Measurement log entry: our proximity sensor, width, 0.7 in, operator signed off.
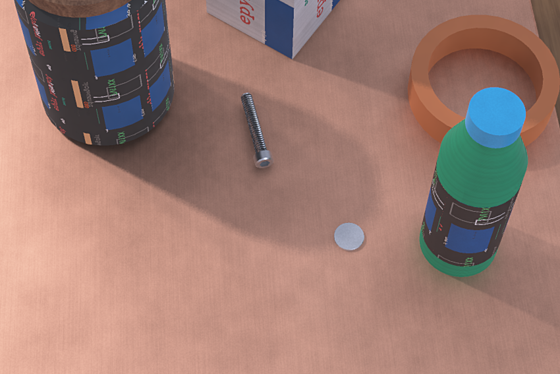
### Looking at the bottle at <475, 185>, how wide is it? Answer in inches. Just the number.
1.9

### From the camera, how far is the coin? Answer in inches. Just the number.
30.4

